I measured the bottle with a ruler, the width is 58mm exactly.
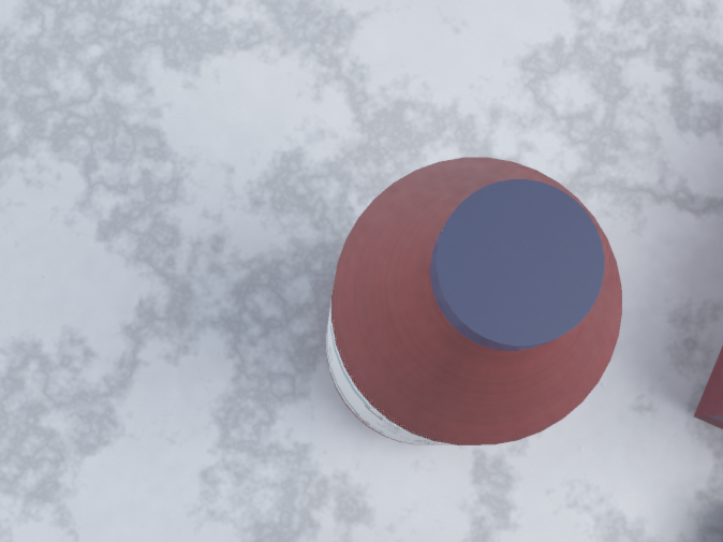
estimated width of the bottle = 58mm
